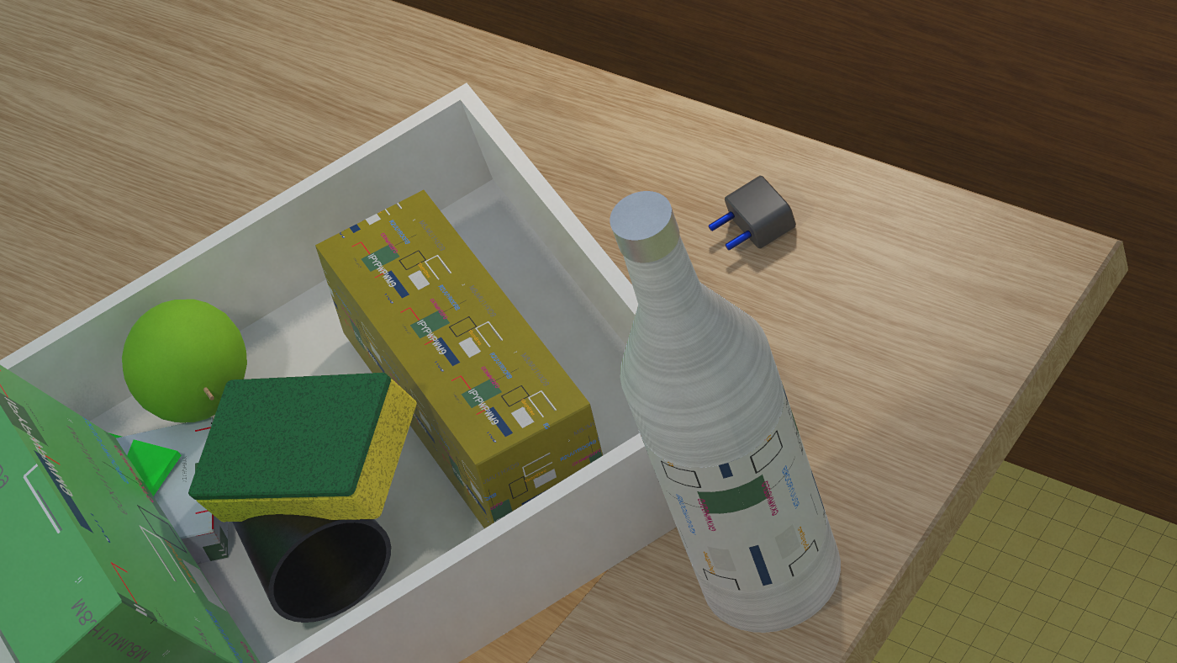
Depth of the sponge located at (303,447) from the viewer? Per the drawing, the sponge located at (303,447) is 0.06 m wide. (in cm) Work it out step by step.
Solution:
True size = 6.0 cm (given)
Endpoints: (301, 376), (303, 515)
Apparent size = √((303 - 301)² + (515 - 376)²) = 139 px
Focal length ≈ 3550 px
Distance = focal length × true size / apparent size = 3550 × 6.0 / 139 = 153.2 cm
